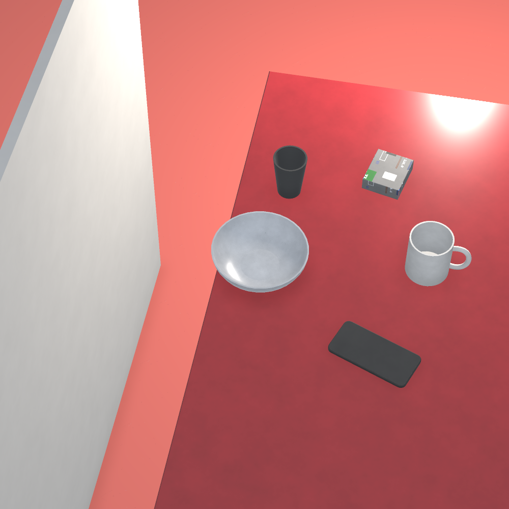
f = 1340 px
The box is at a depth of 262 centimeters.
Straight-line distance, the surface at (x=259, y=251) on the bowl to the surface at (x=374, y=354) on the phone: 31 centimeters.
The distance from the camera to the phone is 239 centimeters.
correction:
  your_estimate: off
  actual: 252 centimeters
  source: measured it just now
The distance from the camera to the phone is 252 centimeters.
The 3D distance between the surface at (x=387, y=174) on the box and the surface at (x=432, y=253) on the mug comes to 21 centimeters.
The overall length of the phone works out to 17 centimeters.
